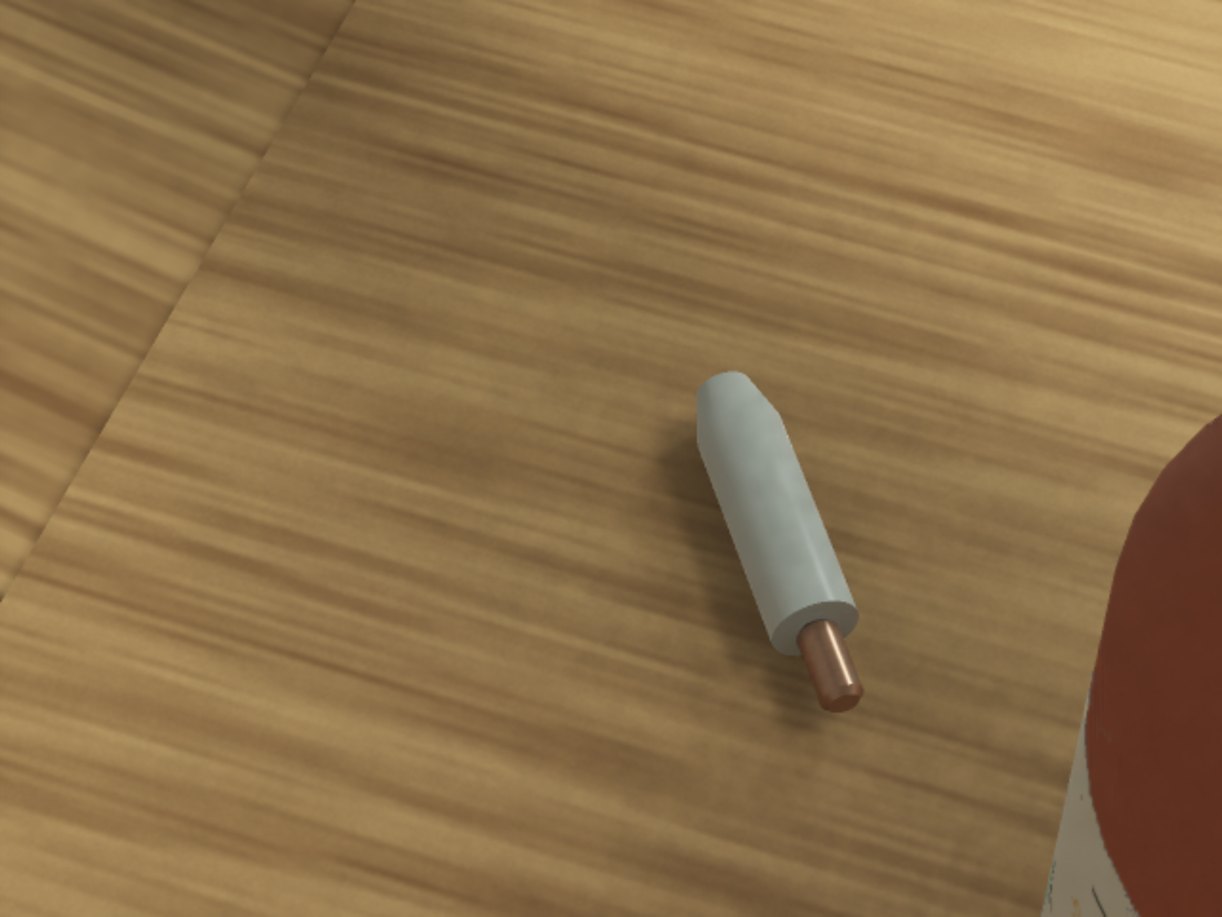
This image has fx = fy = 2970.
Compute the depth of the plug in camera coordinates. About 14.1 in
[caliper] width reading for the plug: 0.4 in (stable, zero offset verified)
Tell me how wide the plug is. 0.4 in
